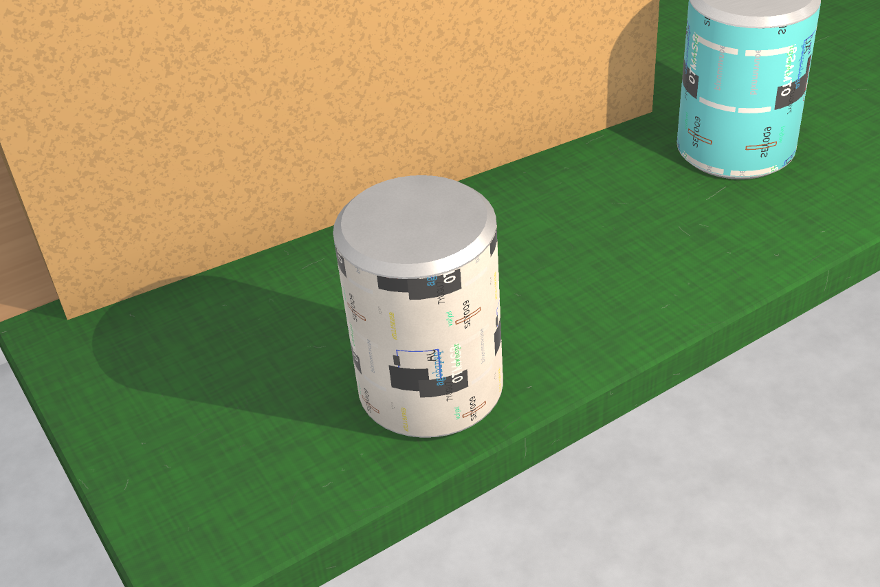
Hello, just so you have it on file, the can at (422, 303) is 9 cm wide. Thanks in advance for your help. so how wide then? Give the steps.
Real span = 9.0 cm, as given
So the width is 9.0 cm.
